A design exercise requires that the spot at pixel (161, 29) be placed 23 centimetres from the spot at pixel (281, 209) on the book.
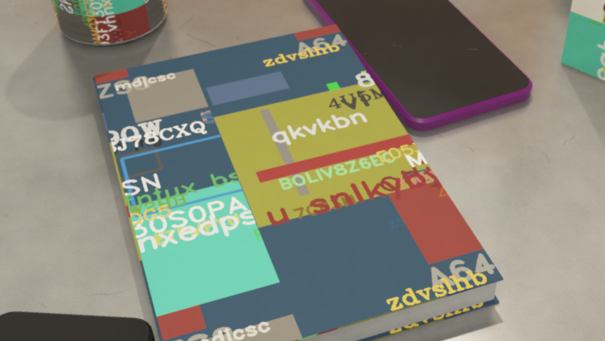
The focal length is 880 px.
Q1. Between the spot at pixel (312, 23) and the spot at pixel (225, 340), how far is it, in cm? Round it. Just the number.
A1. 25

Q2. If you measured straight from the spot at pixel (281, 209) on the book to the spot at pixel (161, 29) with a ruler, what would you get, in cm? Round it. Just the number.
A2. 19

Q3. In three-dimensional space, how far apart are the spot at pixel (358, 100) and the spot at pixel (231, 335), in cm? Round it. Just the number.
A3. 16

